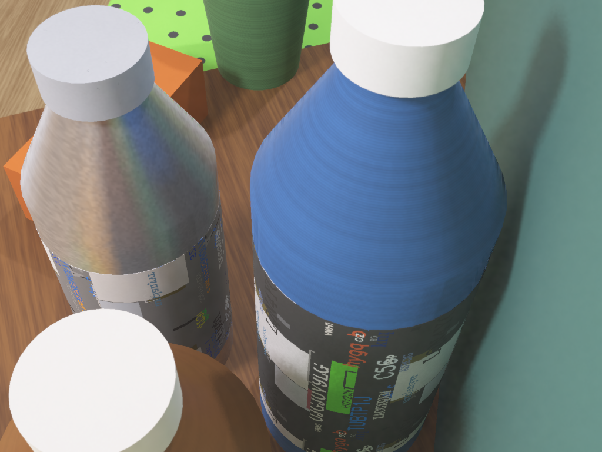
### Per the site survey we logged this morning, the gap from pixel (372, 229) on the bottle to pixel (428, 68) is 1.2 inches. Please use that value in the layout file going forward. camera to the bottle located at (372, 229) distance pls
5.1 inches.

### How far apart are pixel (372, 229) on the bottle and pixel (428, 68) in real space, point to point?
1.2 inches.

